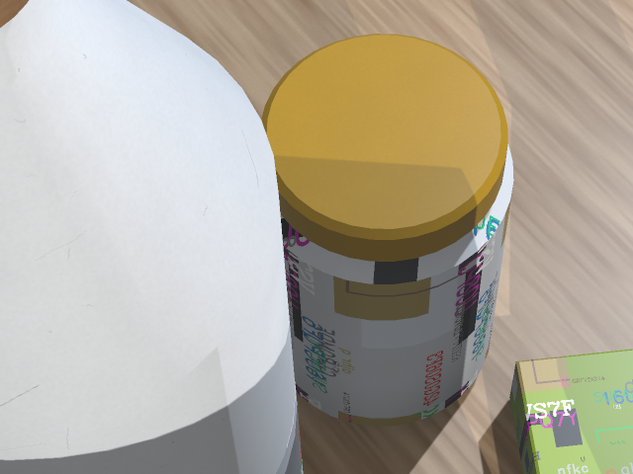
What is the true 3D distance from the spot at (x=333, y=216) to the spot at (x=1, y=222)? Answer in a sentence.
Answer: The Euclidean distance from the spot at (x=333, y=216) to the spot at (x=1, y=222) measures 7.2 in.
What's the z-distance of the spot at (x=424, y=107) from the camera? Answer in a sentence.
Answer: In camera coordinates, the spot at (x=424, y=107) has a depth of 16.9 in.
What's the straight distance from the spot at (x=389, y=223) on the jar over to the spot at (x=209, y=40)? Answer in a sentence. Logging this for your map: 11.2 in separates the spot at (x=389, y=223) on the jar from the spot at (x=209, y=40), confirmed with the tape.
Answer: The distance from the spot at (x=389, y=223) on the jar to the spot at (x=209, y=40) is 11.2 in.
